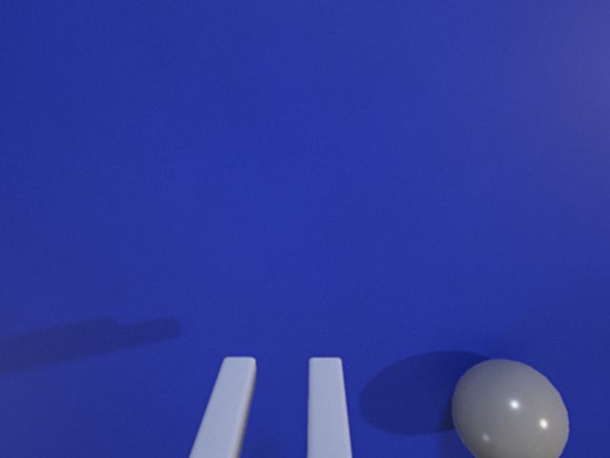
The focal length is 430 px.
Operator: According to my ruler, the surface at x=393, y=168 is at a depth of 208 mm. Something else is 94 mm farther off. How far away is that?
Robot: 302 mm
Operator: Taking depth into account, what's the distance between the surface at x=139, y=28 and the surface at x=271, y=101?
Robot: 68 mm
